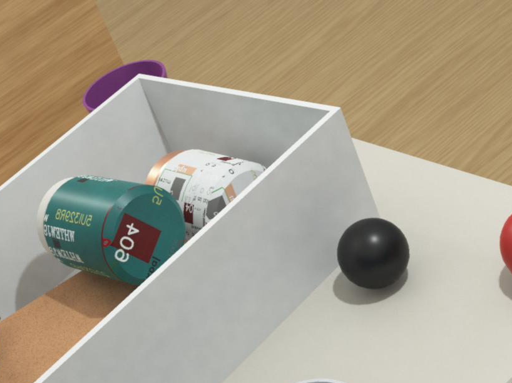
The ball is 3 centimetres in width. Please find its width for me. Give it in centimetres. 3
